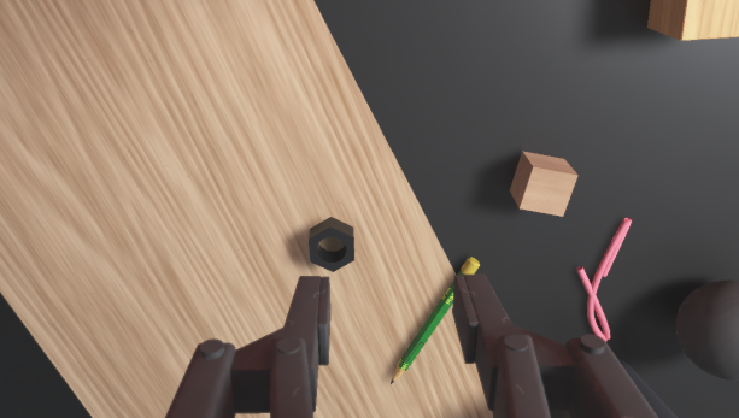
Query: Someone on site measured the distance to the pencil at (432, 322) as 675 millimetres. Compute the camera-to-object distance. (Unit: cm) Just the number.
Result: 67.5
